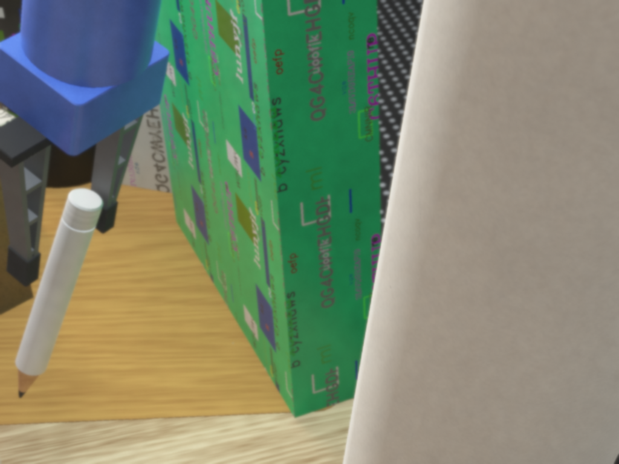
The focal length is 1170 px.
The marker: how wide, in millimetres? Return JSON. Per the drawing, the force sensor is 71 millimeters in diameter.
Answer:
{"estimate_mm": 17}
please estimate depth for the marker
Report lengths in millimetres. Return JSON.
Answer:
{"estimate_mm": 618}
